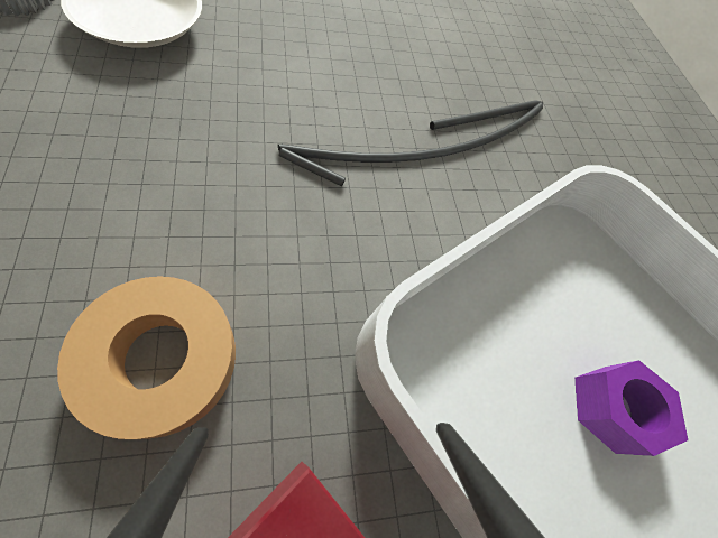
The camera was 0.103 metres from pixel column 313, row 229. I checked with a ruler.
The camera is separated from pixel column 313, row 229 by 0.103 metres.
